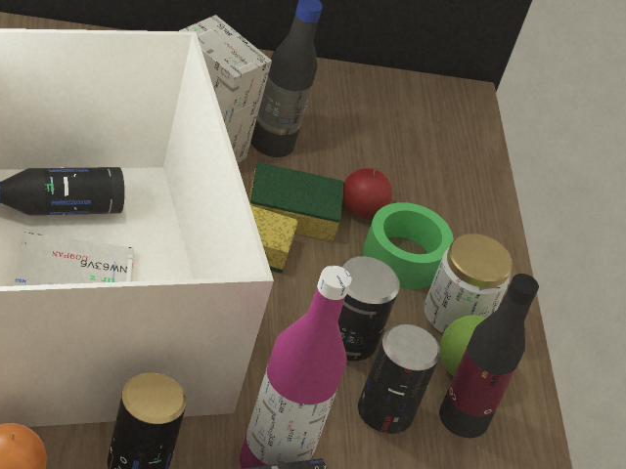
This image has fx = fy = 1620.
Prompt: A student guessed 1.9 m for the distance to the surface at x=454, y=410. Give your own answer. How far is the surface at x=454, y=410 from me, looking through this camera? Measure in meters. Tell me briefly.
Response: Depth: 1.84 m.

